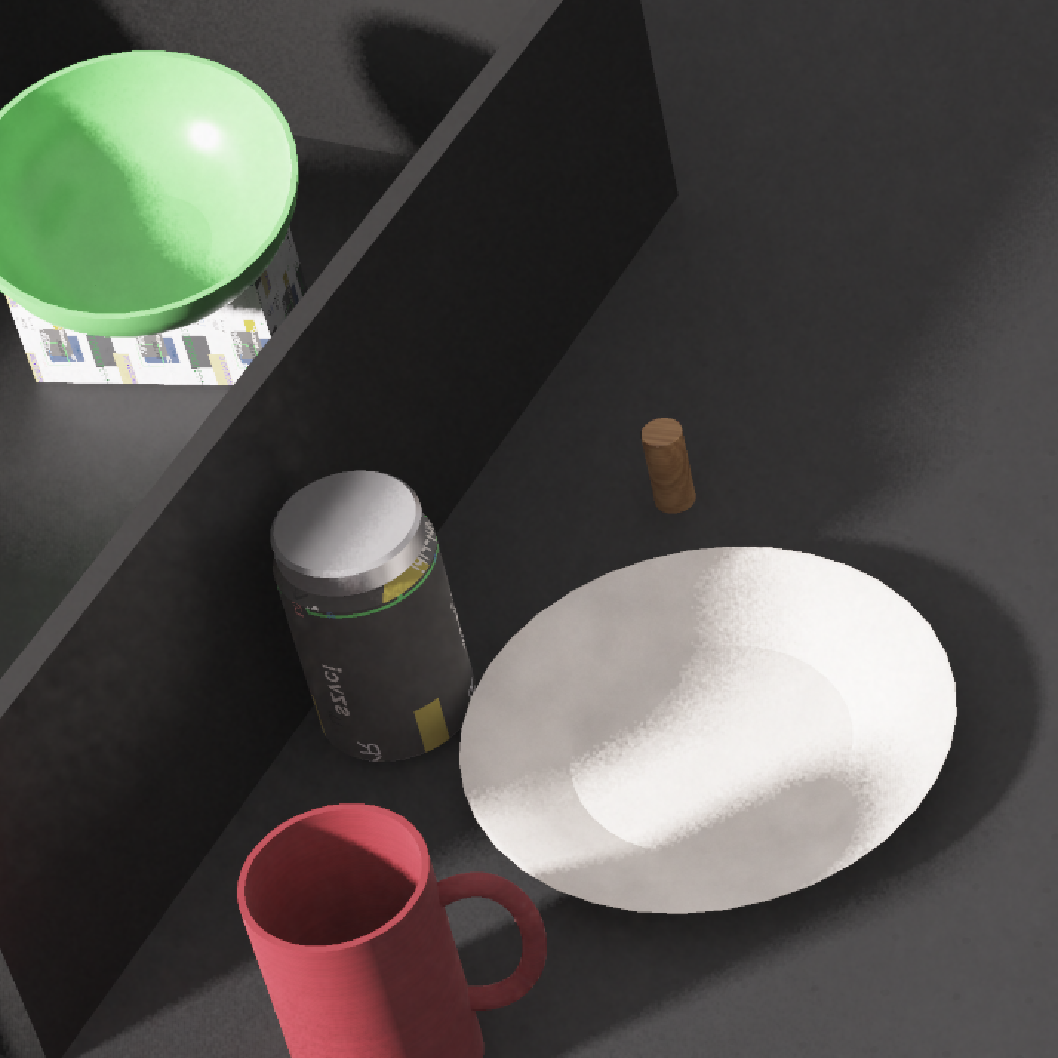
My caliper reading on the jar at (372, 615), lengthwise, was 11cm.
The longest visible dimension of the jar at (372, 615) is 11cm.
